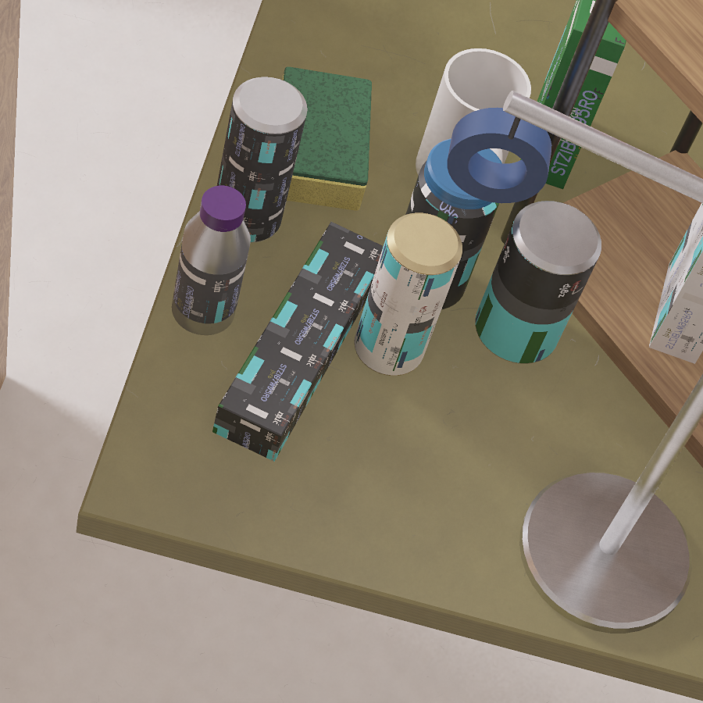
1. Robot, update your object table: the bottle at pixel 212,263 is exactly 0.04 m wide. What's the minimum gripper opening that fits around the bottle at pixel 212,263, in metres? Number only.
0.04
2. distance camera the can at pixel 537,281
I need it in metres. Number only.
1.11
